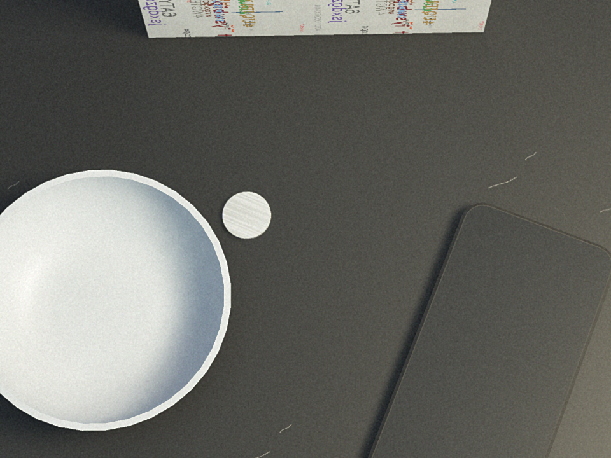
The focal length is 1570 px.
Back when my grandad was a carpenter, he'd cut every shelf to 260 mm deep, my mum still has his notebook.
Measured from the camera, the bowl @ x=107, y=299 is 719 mm away.
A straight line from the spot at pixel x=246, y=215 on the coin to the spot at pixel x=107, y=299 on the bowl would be 75 mm long.
